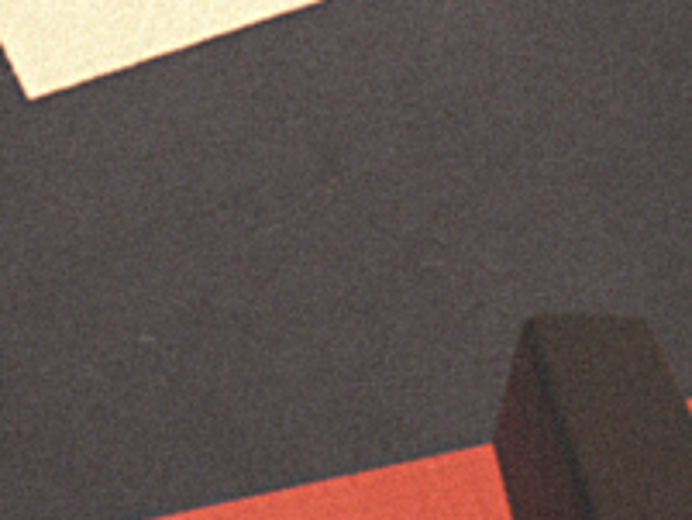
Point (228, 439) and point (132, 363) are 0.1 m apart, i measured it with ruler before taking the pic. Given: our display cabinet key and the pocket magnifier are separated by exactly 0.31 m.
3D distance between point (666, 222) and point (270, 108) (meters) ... 0.27
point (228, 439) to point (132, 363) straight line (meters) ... 0.1
